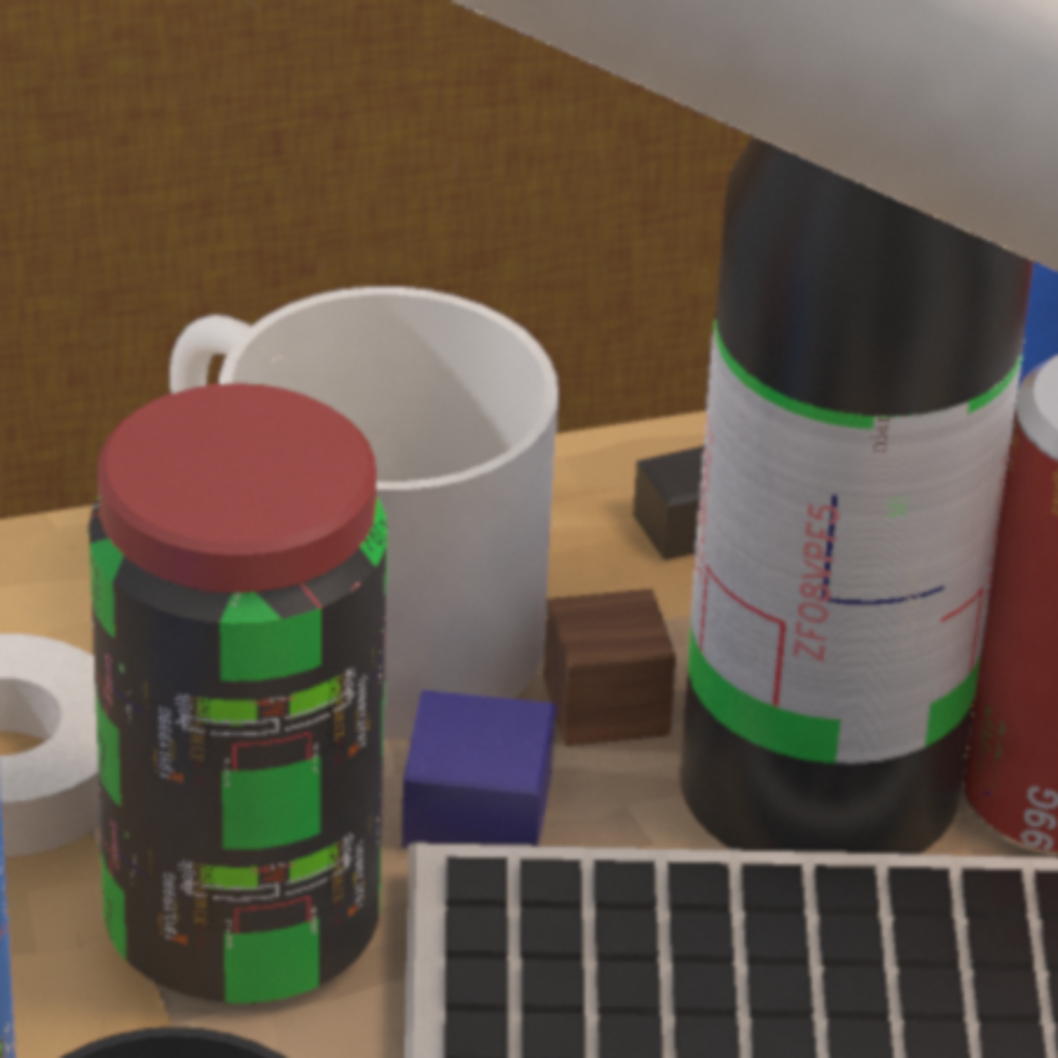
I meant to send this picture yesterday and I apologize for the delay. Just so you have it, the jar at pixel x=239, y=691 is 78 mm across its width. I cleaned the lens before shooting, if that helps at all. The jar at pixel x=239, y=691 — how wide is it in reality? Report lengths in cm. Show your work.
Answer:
True size = 7.8 cm, as given
There's nothing to calculate: the width is 7.8 cm.
